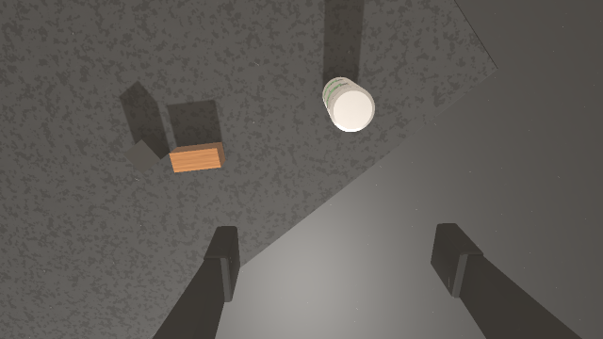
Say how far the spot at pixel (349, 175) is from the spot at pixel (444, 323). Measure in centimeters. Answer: 164.8
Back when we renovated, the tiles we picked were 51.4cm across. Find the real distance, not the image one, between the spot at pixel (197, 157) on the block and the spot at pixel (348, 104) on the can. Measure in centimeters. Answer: 25.6
